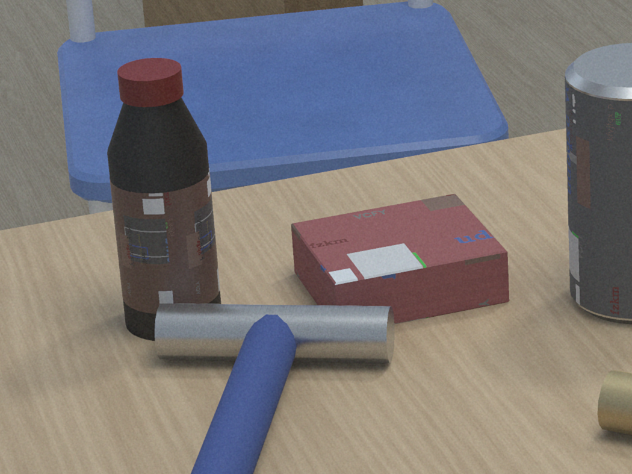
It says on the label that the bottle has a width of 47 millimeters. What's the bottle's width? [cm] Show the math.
Real size ~ 4.7 cm, as given
Answer: 4.7 cm
